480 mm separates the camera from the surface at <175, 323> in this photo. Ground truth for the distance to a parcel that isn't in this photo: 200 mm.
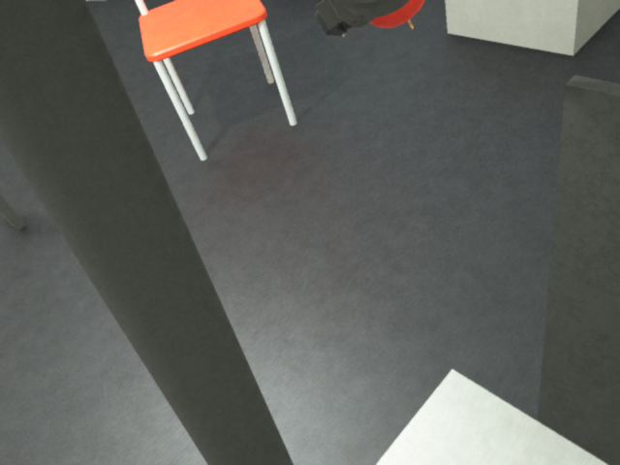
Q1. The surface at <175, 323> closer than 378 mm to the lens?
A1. no

